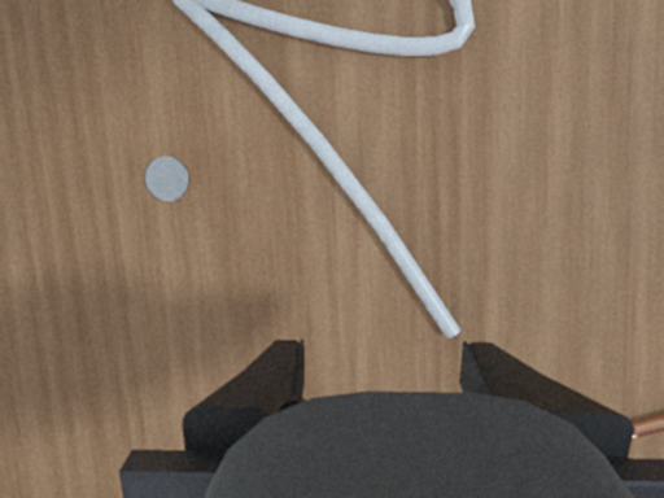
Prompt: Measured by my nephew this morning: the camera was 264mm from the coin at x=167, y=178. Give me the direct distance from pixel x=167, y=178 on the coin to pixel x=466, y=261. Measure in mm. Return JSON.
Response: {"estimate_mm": 161}

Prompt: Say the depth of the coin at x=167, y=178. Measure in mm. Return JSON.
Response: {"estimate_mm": 264}

